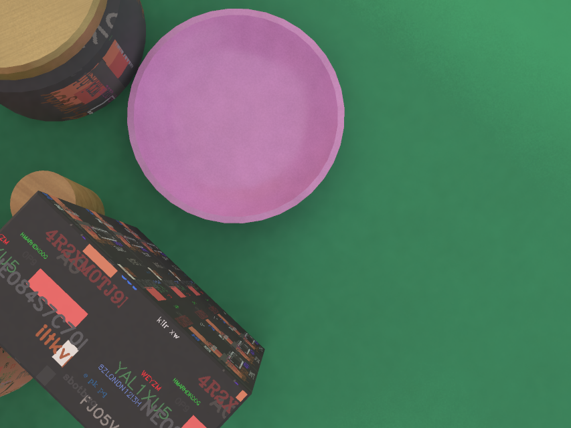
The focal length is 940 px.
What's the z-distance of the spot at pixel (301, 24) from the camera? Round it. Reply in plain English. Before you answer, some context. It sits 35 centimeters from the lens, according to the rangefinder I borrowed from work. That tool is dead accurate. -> The distance between the lens and the spot at pixel (301, 24) is 35 centimeters.
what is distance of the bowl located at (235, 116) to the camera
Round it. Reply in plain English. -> The z-distance from the camera to the bowl located at (235, 116) is 34 centimeters.
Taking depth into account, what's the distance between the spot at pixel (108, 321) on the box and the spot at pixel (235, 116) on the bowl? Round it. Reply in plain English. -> The spot at pixel (108, 321) on the box and the spot at pixel (235, 116) on the bowl are 15 centimeters apart.
